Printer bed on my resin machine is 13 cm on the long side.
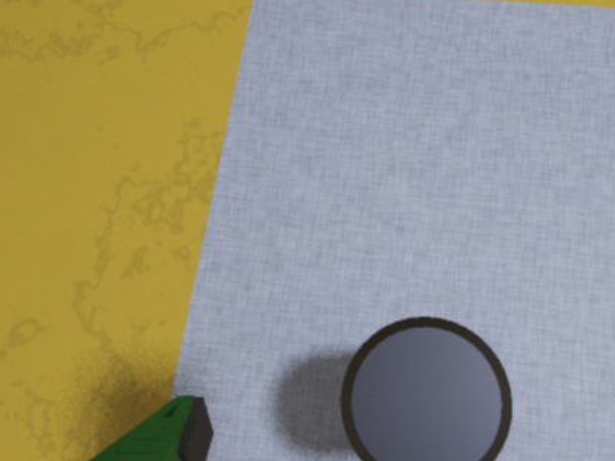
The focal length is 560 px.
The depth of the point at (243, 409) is 30.8 cm.
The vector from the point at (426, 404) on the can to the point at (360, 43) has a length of 25.5 cm.
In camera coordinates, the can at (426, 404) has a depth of 16.5 cm.
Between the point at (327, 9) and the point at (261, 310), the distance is 19.6 cm.
